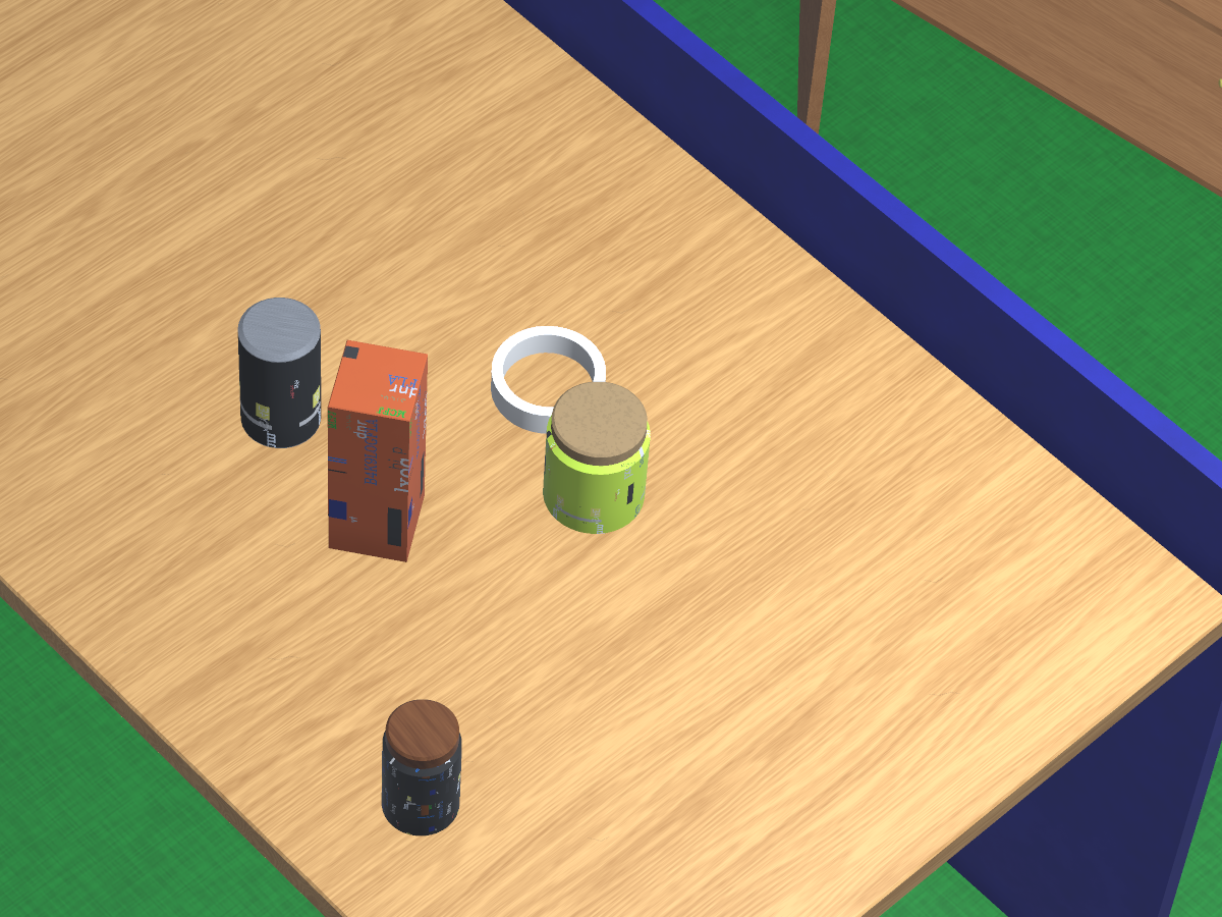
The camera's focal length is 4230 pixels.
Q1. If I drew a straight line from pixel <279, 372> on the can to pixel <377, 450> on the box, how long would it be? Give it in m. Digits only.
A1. 0.14

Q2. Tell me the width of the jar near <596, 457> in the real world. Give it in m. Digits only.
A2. 0.08

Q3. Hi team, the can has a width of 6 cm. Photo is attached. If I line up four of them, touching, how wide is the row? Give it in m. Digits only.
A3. 0.24

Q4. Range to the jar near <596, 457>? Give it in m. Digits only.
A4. 3.11

